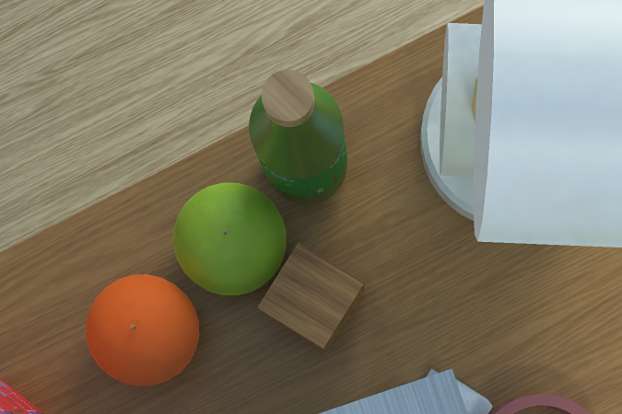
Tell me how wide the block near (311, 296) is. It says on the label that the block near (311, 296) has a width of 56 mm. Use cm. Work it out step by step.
Physical span ≈ 5.6 cm (your figure)
No estimate is needed, so the answer is 5.6 cm.
